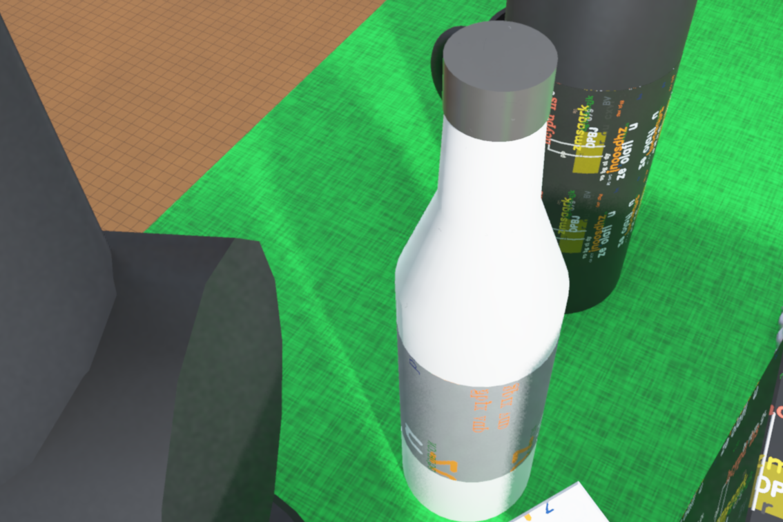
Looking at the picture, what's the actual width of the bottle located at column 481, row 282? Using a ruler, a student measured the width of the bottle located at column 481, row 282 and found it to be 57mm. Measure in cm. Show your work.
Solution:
True size = 5.7 cm (given)
There's nothing to calculate: the width is 5.7 cm.
